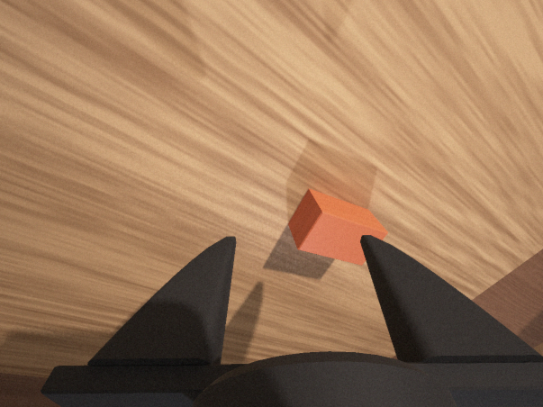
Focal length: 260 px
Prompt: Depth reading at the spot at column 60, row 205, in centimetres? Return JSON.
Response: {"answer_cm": 13.5}

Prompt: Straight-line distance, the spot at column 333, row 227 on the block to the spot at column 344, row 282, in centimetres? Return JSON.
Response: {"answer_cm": 8.8}

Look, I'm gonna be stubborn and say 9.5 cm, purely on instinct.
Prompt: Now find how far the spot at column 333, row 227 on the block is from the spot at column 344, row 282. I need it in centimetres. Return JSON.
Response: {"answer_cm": 8.8}

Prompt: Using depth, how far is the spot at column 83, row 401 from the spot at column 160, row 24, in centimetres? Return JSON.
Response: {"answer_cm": 12.4}

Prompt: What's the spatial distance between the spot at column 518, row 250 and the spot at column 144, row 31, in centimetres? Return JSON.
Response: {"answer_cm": 31.3}

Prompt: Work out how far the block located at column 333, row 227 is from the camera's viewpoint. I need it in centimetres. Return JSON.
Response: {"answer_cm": 14.2}

